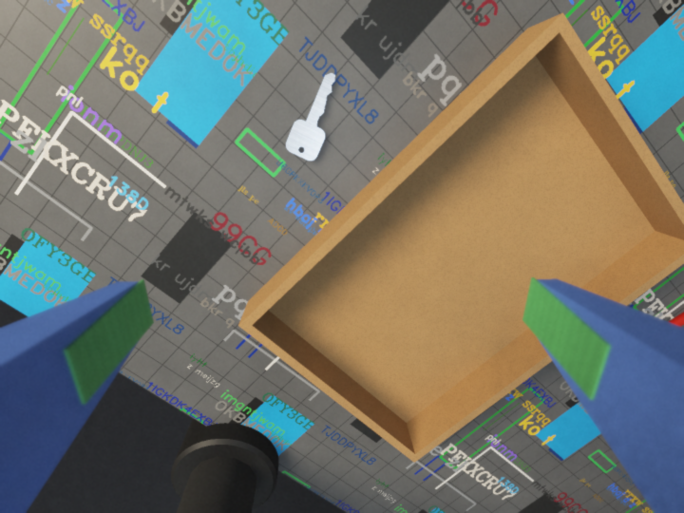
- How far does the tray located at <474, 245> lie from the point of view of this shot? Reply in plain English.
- I'd say 275 mm.
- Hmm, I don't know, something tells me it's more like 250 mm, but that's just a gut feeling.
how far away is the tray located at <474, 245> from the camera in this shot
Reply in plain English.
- Close to 275 mm.
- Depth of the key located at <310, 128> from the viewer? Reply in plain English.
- Somewhere near 241 mm.
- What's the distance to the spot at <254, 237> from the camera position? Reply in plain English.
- 267 mm from the camera.
